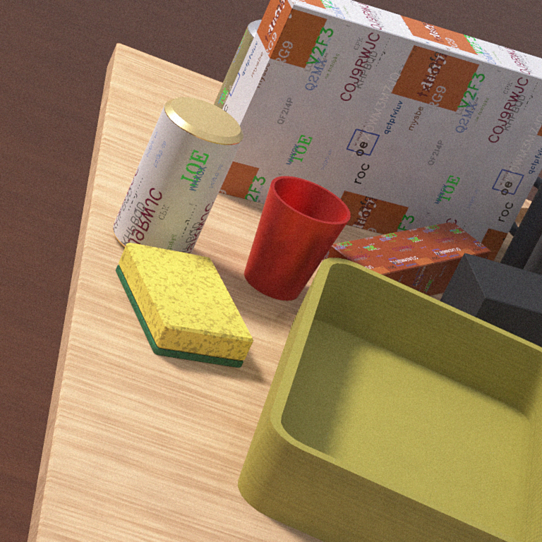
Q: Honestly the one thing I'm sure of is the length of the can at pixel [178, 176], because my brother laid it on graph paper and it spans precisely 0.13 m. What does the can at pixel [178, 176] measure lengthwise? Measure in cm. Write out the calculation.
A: Physical size: about 13.0 cm, as given
There's nothing to calculate: the length is 13.0 cm.
